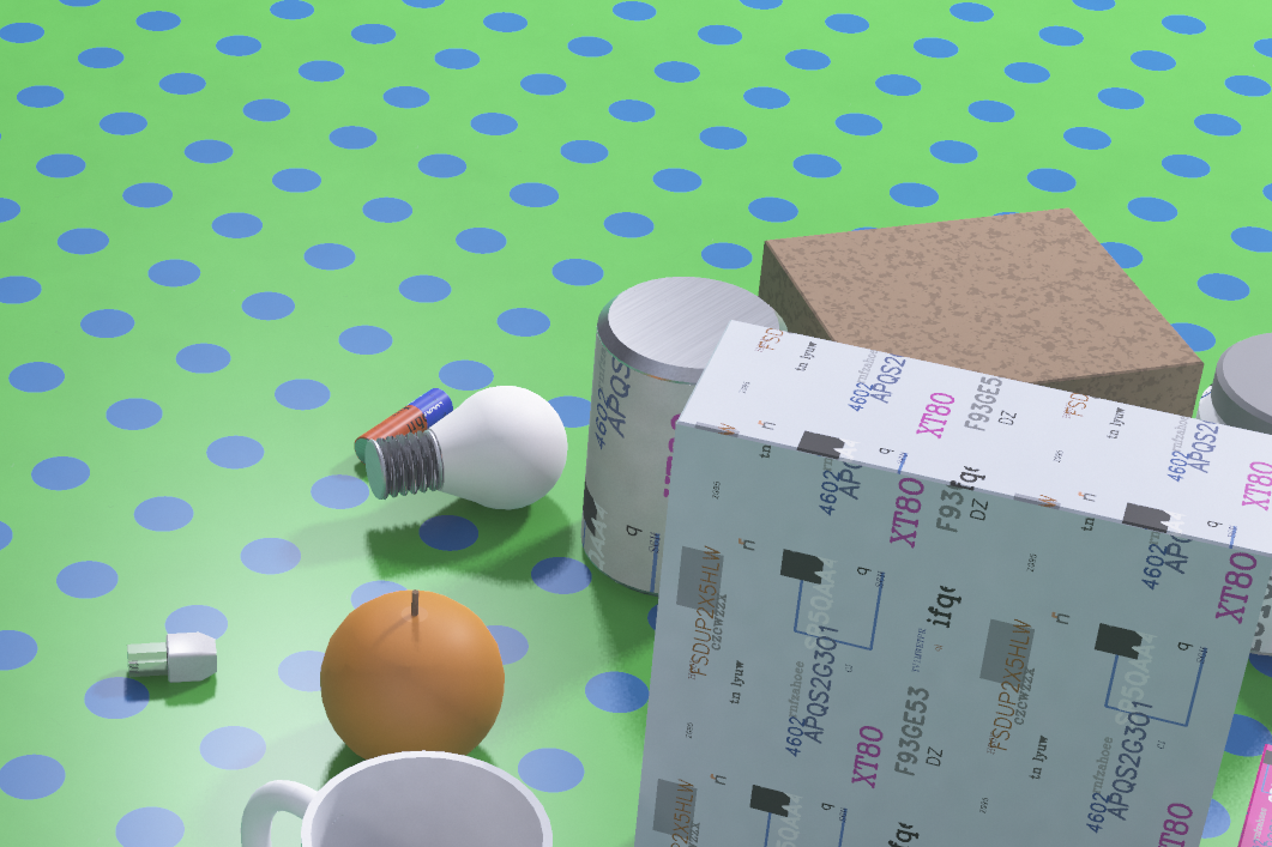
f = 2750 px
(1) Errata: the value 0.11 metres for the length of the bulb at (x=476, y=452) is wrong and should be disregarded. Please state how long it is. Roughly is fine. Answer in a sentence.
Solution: It measures roughly 0.08 metres.
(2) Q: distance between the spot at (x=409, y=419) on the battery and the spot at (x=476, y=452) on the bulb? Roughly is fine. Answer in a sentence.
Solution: I get 0.07 metres.
